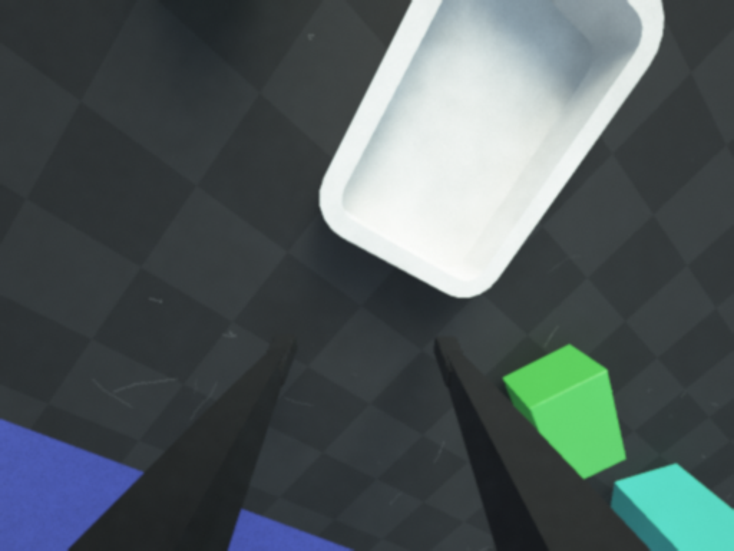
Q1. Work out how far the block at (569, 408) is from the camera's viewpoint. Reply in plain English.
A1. Approximately 15 cm.

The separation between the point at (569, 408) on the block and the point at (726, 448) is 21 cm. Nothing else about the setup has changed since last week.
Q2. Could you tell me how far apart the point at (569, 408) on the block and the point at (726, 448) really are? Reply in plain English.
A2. I'll go with the given 21 cm.

